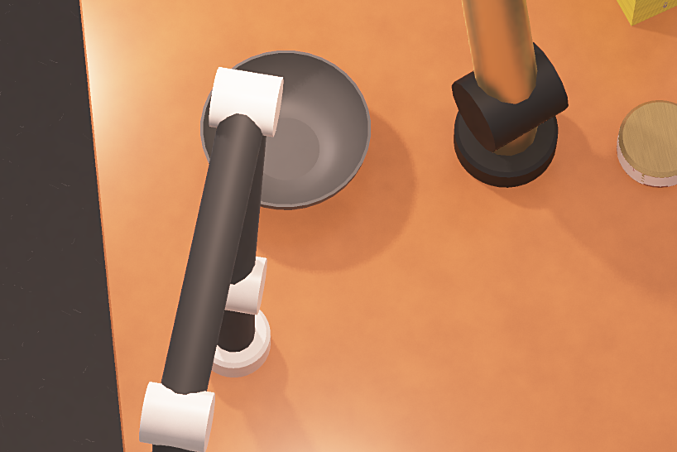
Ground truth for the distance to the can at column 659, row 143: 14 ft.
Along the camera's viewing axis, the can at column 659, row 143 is 14 ft out.
